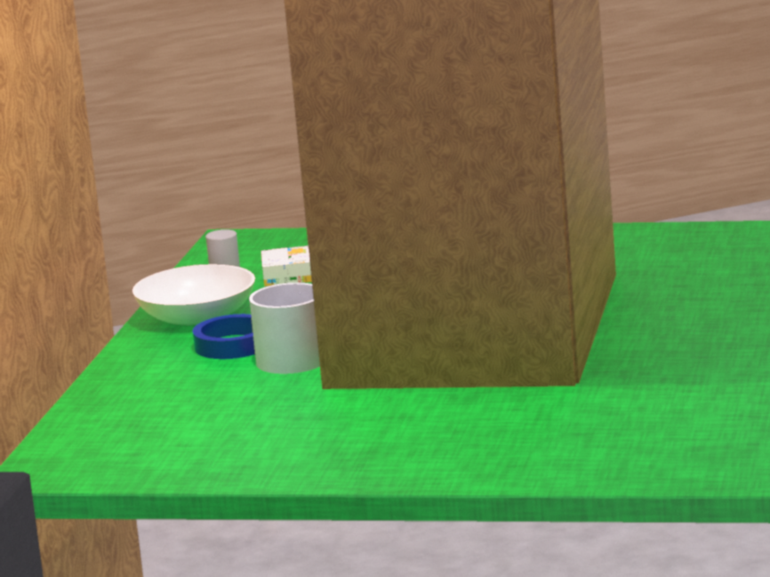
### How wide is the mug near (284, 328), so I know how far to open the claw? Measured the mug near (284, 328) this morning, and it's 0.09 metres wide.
0.09 metres

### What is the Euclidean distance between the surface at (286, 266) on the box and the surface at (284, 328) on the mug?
0.41 metres

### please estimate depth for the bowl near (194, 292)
4.33 metres

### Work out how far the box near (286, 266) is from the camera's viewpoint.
4.37 metres

